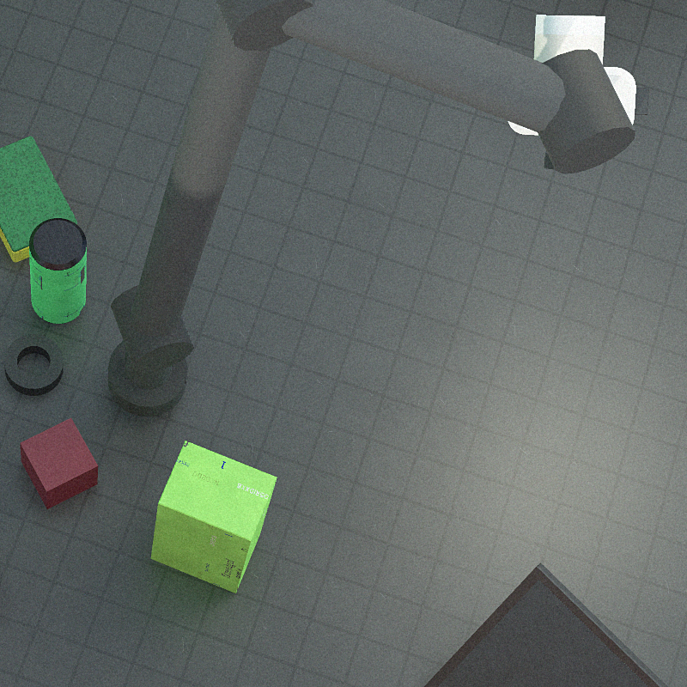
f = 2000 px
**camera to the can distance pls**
about 1.83 m

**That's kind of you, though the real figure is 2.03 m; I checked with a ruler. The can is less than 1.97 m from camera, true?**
no

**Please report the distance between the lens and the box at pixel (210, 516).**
about 1.89 m

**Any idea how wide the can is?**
about 0.06 m

